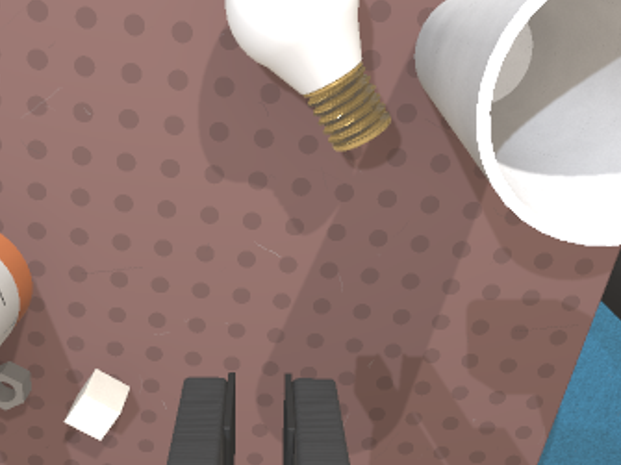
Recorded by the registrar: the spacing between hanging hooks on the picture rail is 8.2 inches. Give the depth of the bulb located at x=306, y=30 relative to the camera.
around 7.4 inches
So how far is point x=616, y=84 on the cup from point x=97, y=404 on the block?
around 9.9 inches
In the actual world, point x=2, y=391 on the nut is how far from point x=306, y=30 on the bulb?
around 9.3 inches
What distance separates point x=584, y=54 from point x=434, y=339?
around 5.8 inches
